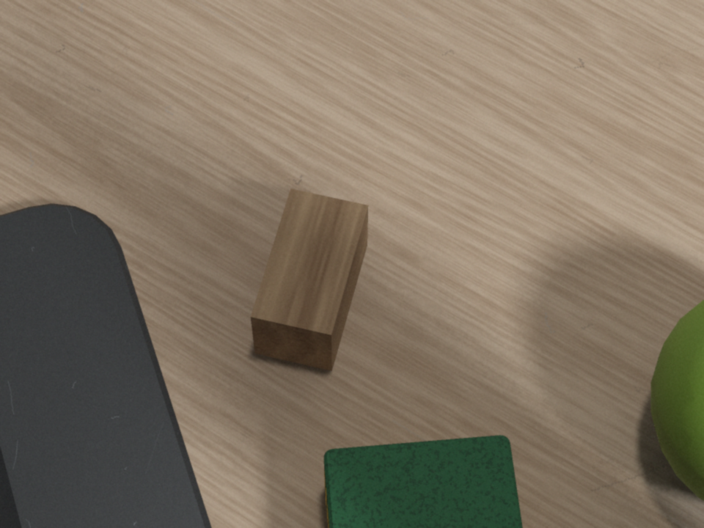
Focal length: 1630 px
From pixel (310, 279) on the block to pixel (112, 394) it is 7.2 centimetres.
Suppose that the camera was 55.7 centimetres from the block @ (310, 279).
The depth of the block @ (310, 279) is 55.7 centimetres.
